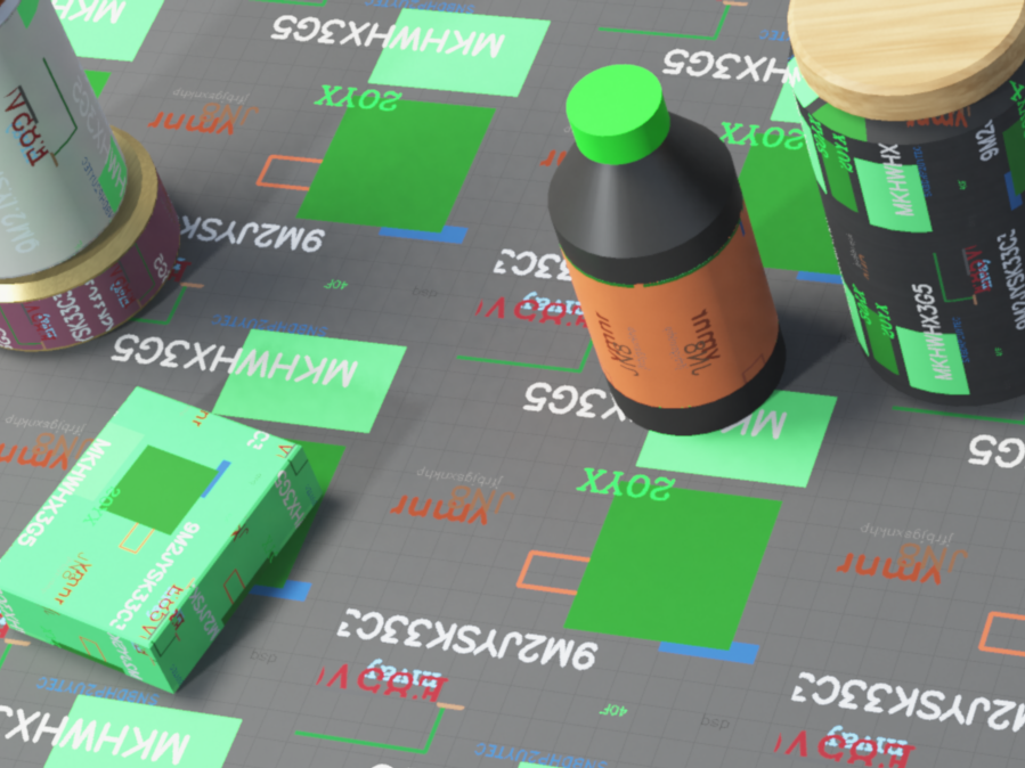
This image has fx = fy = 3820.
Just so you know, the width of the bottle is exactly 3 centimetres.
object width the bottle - 3 centimetres
